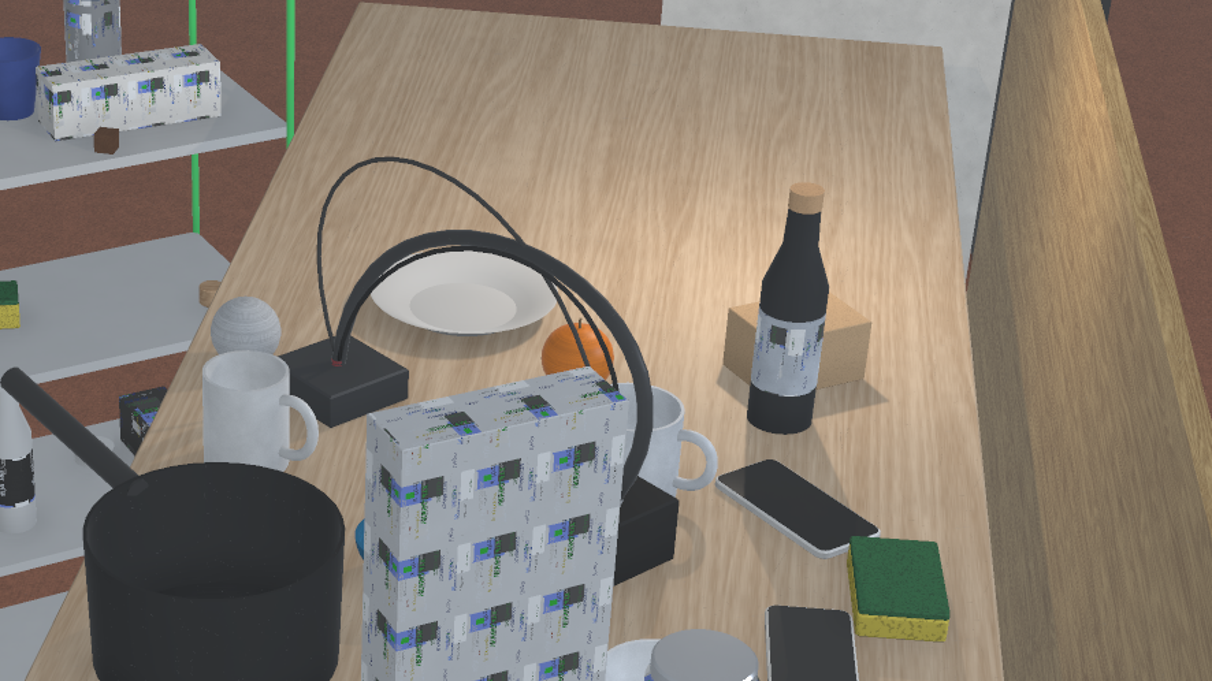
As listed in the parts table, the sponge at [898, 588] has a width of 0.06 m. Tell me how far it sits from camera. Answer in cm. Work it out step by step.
Actual size = 6.0 cm, as given
Endpoints: (849, 585), (946, 592)
Size in the image = sqrt((946 - 849)^2 + (592 - 585)^2) = 97 px
Focal length ≈ 2440 px
Distance from the camera = focal length * actual size / size in the image = 2440 * 6.0 / 97 = 150.9 cm
